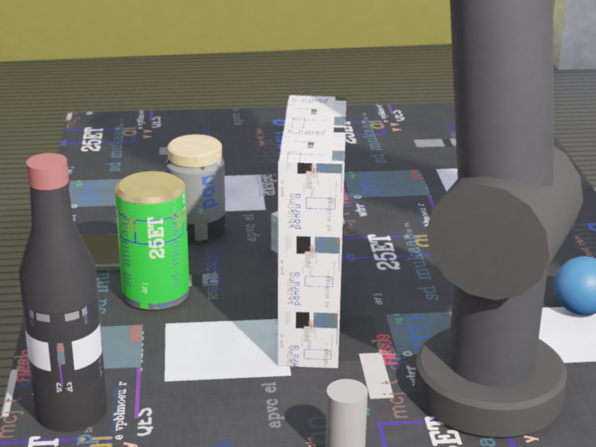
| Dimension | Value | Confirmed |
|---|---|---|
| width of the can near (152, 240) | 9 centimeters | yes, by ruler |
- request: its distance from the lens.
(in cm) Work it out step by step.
Actual size ≈ 9.0 cm (from the question)
Endpoints: (119, 243), (187, 238)
Apparent size = √((187 − 119)² + (243 − 238)²) = 68 px
Focal length ≈ 1160 px
Distance from the camera = focal length × actual size / apparent size = 1160 × 9.0 / 68 = 153.5 cm
